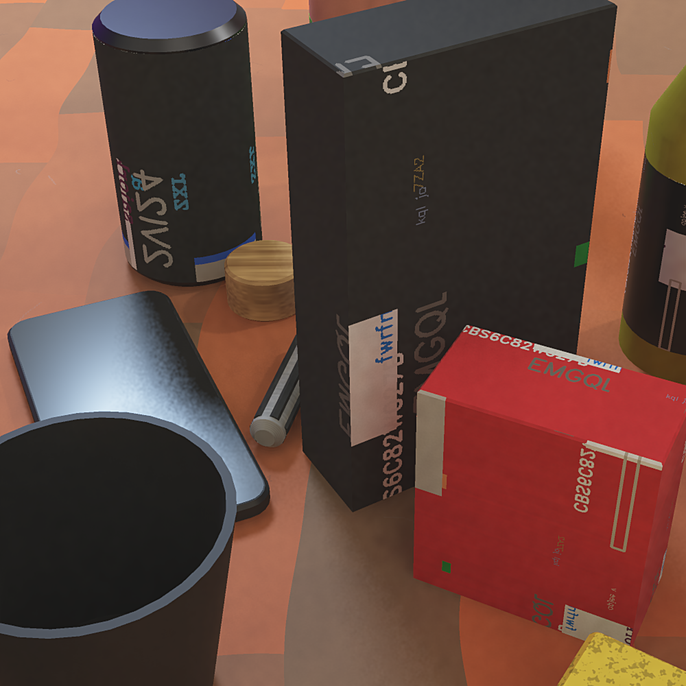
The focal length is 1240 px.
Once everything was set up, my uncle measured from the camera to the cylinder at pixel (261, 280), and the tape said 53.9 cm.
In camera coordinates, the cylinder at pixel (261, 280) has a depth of 53.9 cm.
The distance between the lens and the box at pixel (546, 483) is 37.3 cm.
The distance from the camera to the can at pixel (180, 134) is 52.4 cm.
